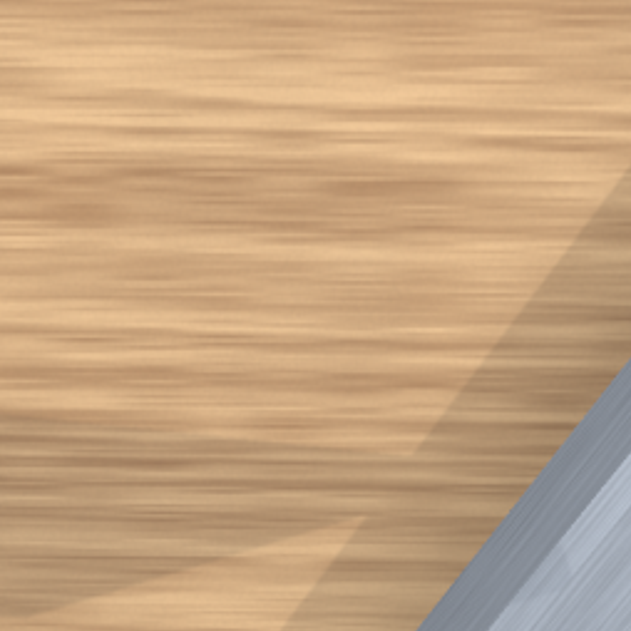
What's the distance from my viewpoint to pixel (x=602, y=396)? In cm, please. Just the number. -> 15.7
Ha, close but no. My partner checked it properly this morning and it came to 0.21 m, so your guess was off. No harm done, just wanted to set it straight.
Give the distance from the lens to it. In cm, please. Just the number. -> 21
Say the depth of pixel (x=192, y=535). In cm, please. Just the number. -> 22.1
